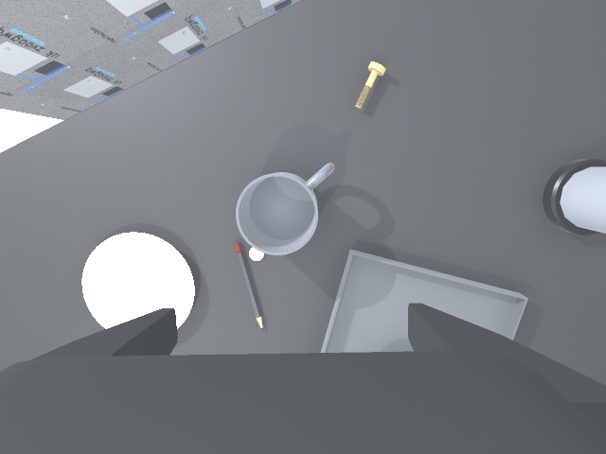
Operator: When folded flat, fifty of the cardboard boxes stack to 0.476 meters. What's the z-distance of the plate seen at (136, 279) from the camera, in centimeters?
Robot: about 50 centimeters
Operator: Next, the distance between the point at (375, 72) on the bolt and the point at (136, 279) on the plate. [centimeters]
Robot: about 38.8 centimeters
